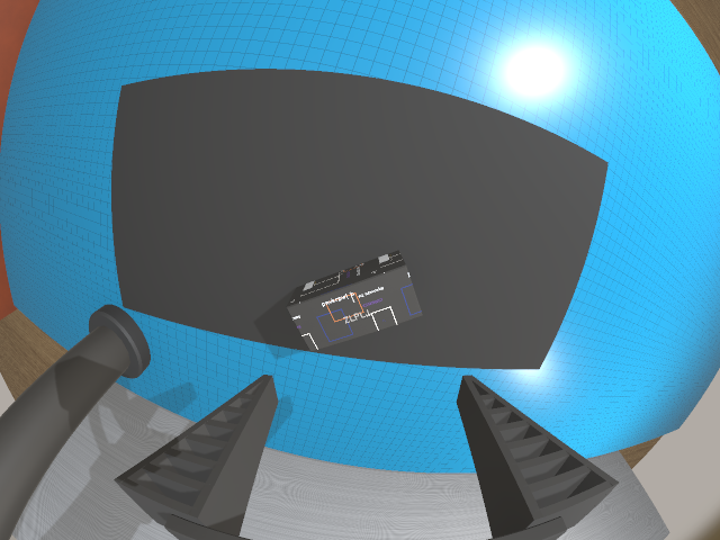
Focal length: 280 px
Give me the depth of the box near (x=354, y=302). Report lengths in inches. around 7.2 inches
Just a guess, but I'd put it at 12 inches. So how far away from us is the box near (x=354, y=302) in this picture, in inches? around 7.2 inches
